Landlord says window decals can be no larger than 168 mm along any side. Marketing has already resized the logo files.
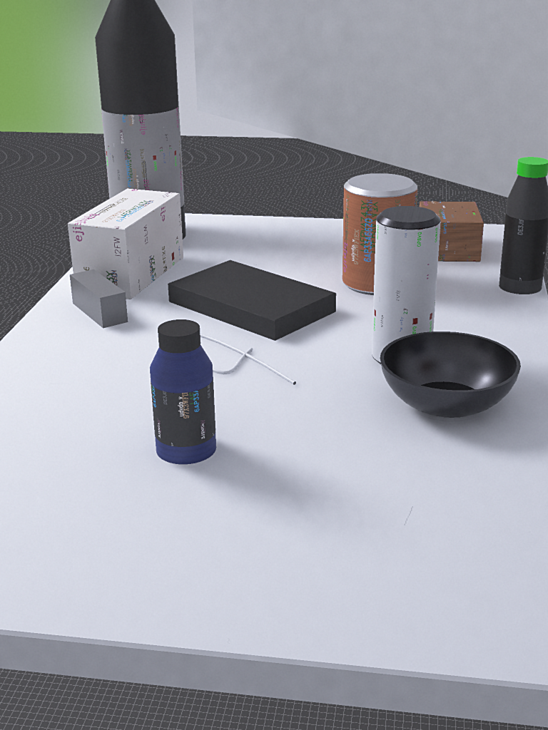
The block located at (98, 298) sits 928 mm from the camera.
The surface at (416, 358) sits 824 mm from the camera.
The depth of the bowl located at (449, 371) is 824 mm.
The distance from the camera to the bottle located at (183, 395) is 691 mm.
